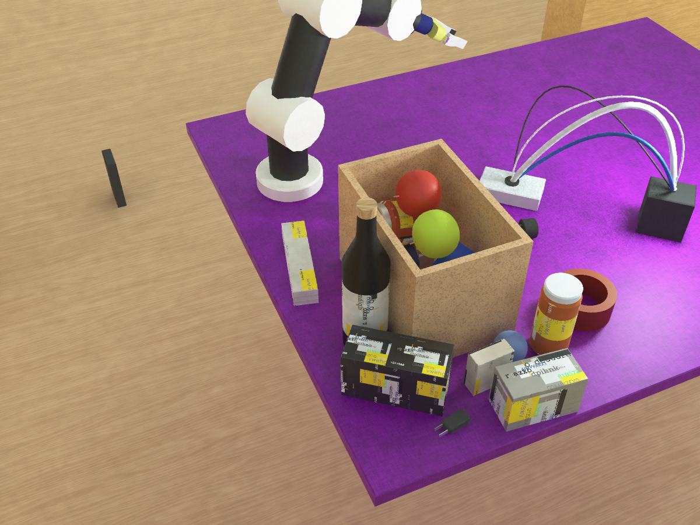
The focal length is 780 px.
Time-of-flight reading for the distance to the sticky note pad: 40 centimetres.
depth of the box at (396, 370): 117.4 centimetres
